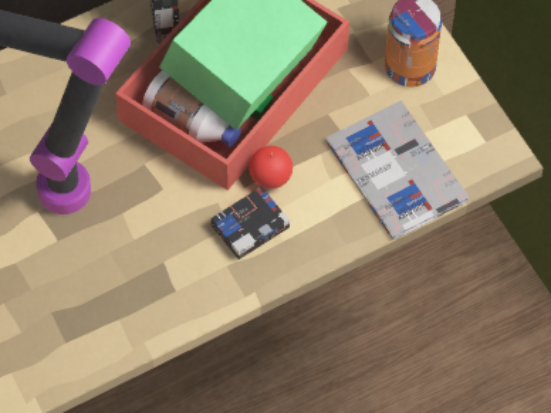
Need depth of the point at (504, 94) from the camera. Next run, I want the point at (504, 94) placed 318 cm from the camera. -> 425 cm
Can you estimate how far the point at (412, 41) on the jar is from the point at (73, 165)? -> 52 cm
